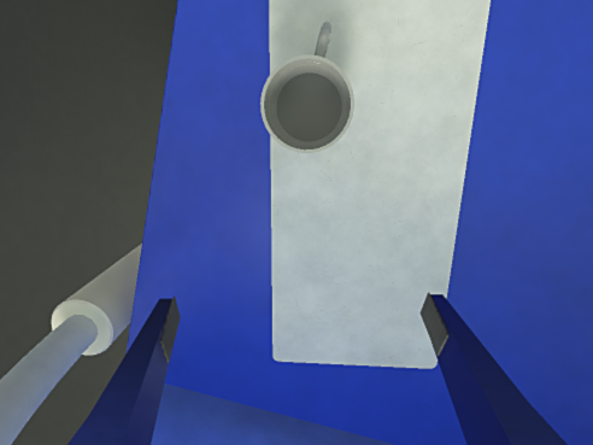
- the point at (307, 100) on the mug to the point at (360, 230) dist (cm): 17.2
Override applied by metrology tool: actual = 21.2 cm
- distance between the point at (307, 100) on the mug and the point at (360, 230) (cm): 21.2
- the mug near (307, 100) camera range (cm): 49.5
